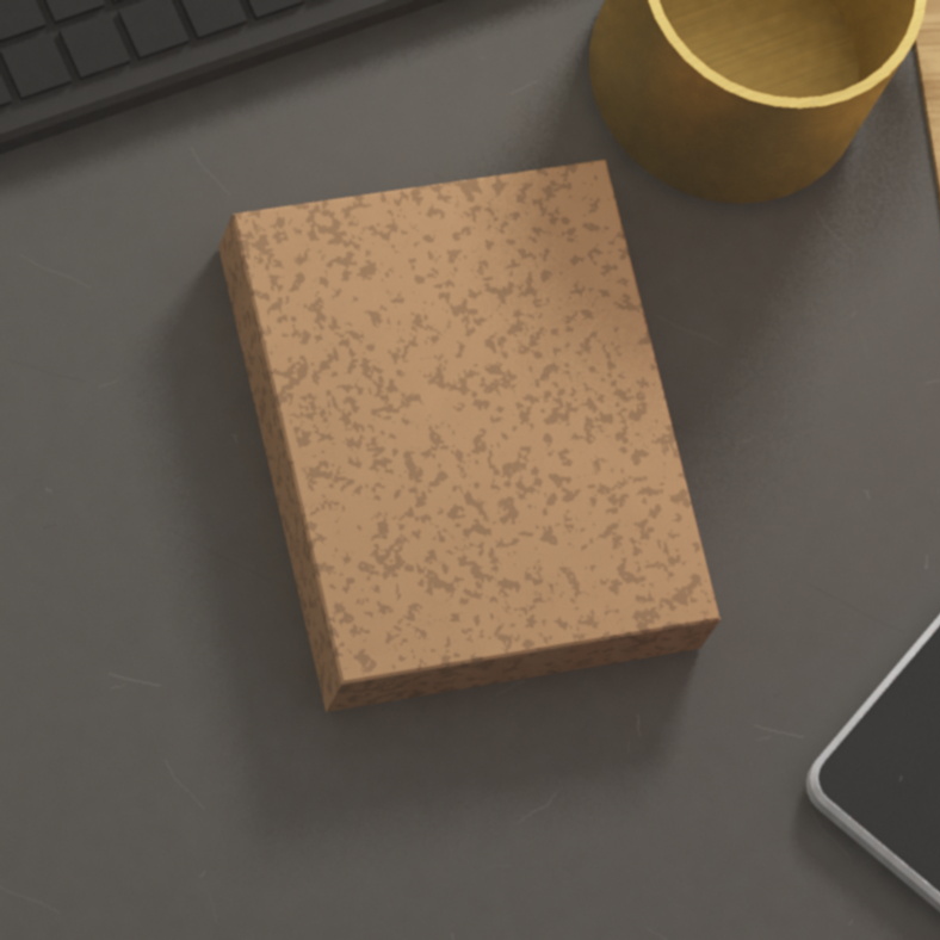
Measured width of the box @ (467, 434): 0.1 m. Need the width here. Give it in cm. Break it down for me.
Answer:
True size ≈ 10.0 cm (given)
Answer: 10.0 cm
